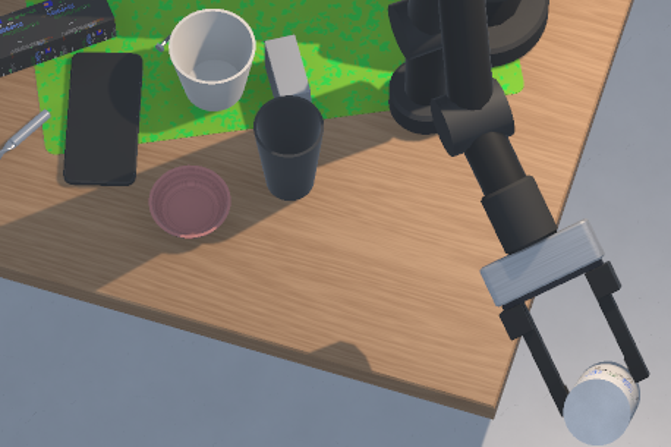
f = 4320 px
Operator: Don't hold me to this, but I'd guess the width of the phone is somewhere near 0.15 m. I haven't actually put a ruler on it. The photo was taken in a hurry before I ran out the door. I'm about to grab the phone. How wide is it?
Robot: 0.07 m.
